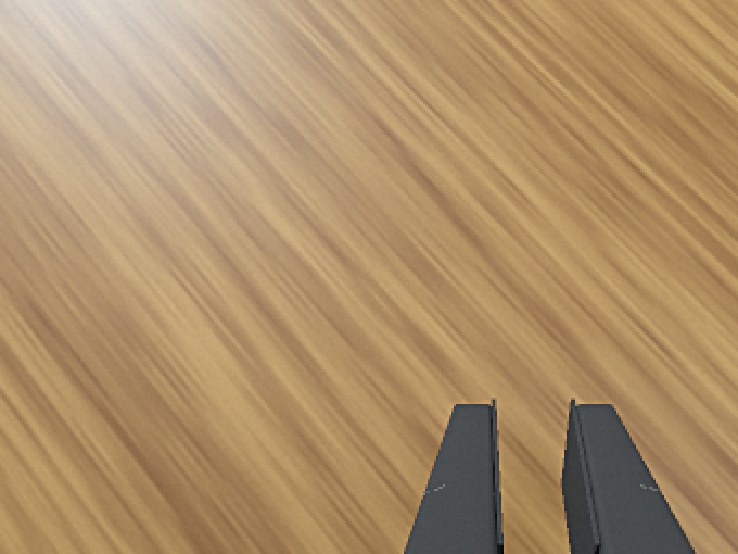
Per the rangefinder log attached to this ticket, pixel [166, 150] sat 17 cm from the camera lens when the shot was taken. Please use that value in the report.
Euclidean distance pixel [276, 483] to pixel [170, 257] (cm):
5
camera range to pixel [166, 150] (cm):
17
